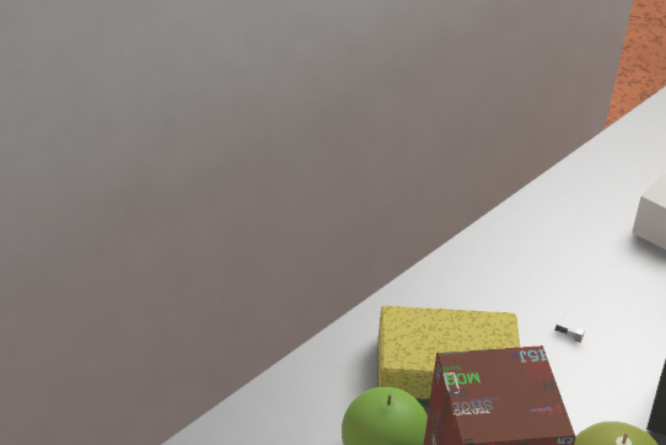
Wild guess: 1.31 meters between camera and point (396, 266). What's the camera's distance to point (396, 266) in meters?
1.59 meters
